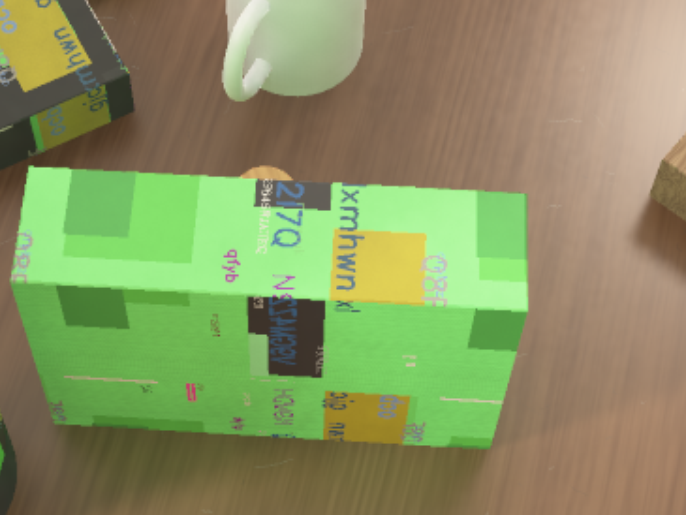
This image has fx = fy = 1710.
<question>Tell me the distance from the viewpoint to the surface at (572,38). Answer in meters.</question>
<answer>0.945 metres</answer>
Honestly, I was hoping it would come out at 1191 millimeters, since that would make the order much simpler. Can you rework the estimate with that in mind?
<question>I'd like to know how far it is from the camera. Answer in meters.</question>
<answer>0.945 metres</answer>
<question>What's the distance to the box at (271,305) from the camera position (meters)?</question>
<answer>0.704 metres</answer>
